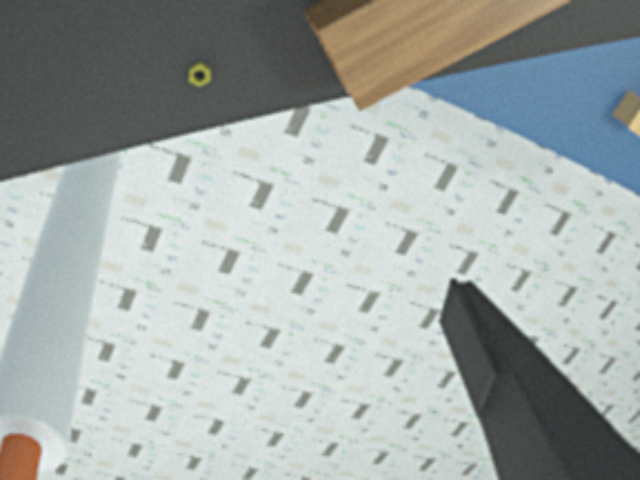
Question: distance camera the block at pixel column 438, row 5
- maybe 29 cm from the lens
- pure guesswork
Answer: 35 cm

